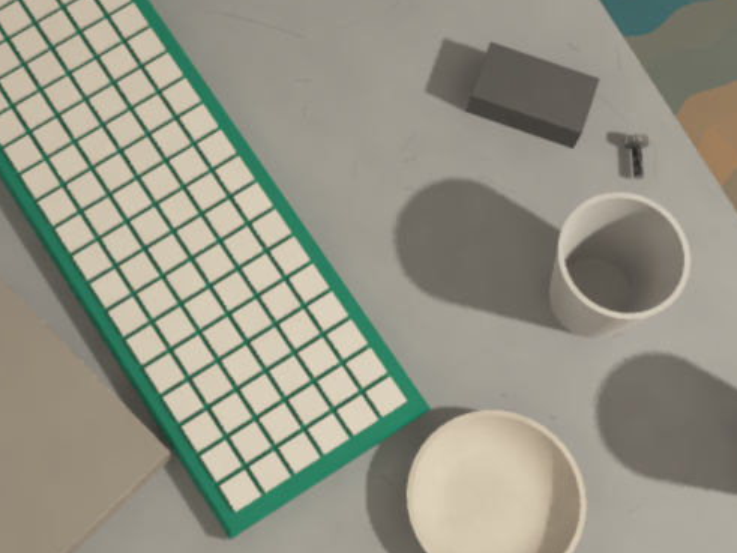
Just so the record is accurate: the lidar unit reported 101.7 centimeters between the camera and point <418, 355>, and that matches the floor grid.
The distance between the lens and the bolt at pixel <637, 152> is 105.2 centimeters.
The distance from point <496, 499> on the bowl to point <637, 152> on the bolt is 21.8 centimeters.
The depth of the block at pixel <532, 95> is 103.9 centimeters.
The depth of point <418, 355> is 101.7 centimeters.
